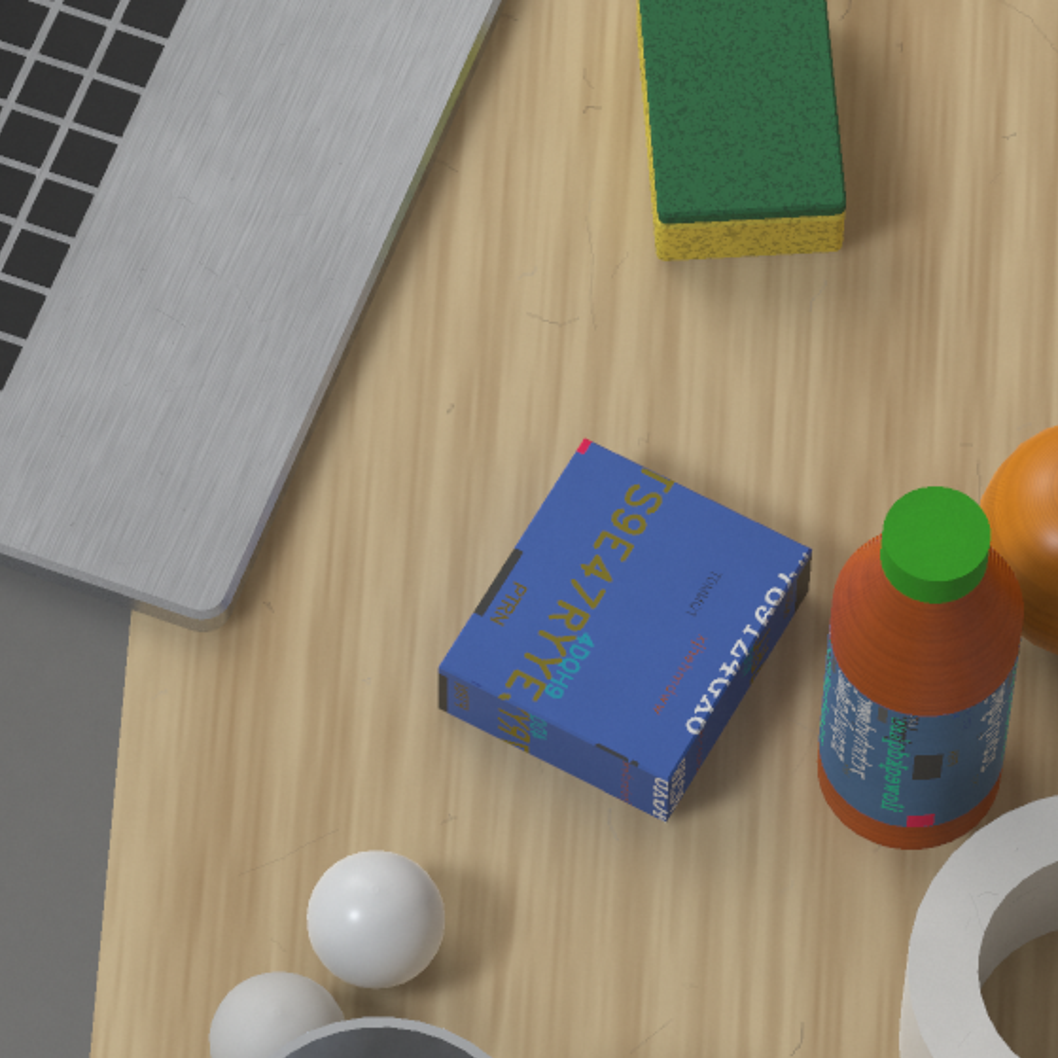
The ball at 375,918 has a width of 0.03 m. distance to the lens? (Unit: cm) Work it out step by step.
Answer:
True span ~ 3.0 cm (given)
Edge pixels: (307, 918), (443, 918)
Span in pixels = 443 - 307 = 136 px
Focal length ~ 7580 px
Distance = focal length * true span / span in pixels = 7580 * 3.0 / 136 = 167.2 cm
